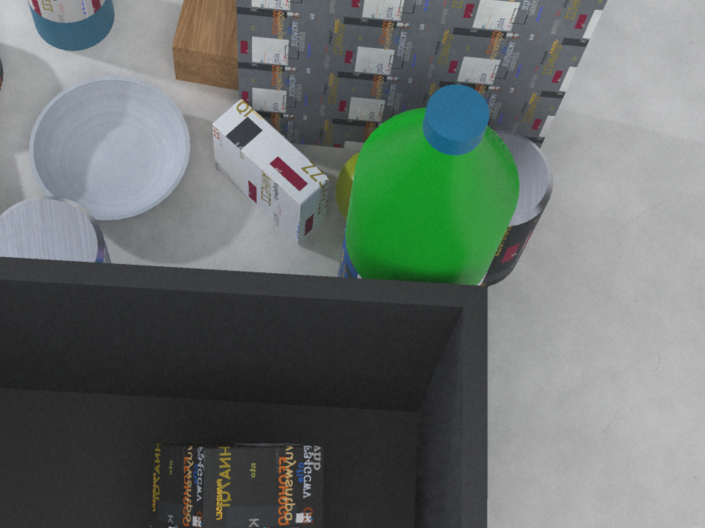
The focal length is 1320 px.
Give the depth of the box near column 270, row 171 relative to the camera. 87.3 cm
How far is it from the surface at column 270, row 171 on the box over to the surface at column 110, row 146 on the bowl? 14.2 cm
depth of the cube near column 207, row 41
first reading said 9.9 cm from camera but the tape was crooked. 93.3 cm
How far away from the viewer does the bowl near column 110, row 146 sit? 94.6 cm
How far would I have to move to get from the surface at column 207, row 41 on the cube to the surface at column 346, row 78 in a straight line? 12.5 cm
